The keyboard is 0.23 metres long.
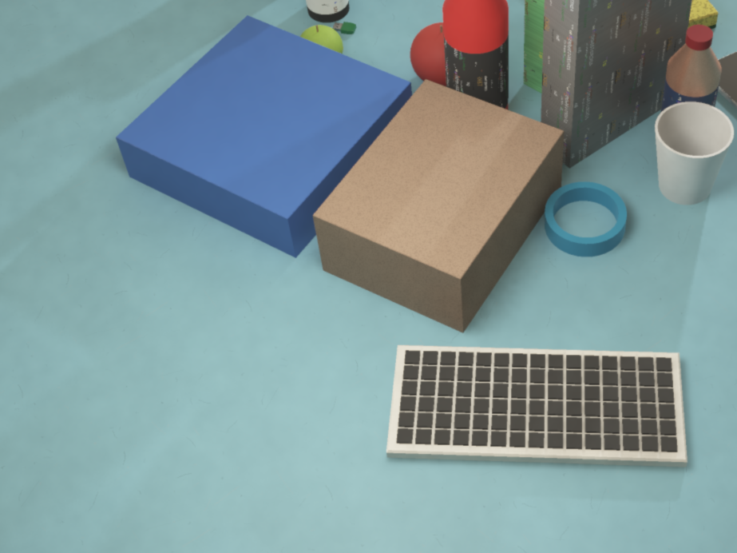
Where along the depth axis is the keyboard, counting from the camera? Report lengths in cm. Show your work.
Physical size = 23.0 cm, as given
Edge pixels: (392, 400), (682, 410)
Apparent size = √((682 - 392)² + (410 - 400)²) = 290 px
Focal length ≈ 1220 px
Distance from the camera = focal length × physical size / apparent size = 1220 × 23.0 / 290 = 96.8 cm
